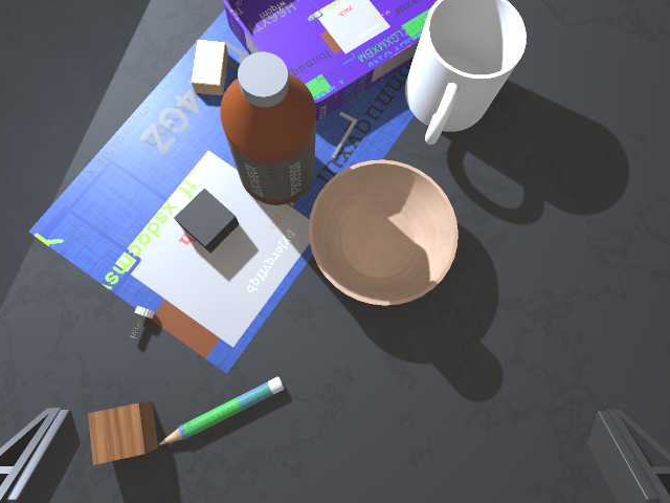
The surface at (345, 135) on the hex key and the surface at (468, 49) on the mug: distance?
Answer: 13.8 cm
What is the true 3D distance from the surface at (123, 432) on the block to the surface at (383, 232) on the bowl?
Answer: 25.3 cm
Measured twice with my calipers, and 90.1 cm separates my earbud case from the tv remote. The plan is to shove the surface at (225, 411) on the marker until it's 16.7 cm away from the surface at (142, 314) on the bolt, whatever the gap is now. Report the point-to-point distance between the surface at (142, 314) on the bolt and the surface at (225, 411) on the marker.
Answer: 10 cm
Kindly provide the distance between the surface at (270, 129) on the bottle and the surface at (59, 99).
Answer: 110.4 cm
